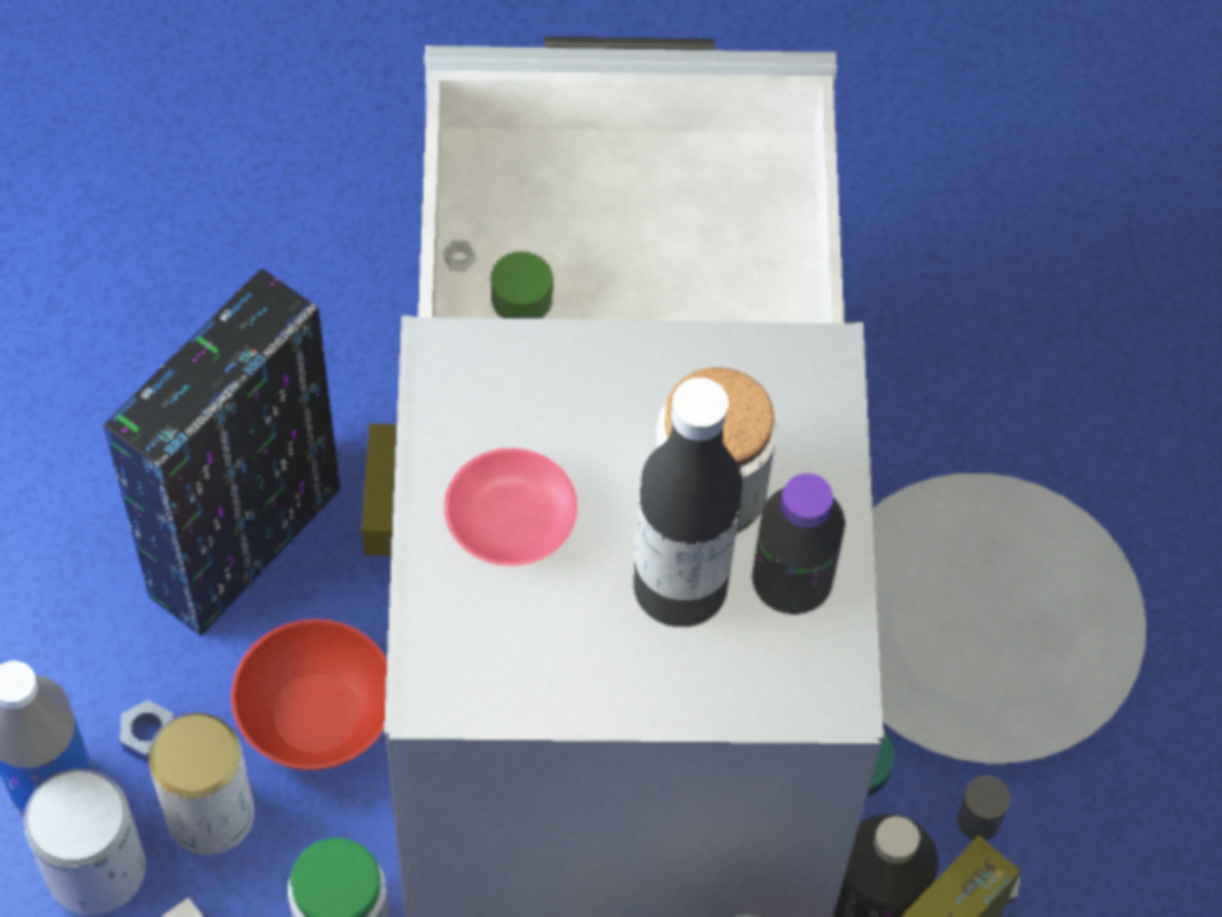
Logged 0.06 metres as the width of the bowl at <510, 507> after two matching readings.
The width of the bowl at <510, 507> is 0.06 metres.
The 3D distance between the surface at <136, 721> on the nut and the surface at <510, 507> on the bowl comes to 0.37 metres.
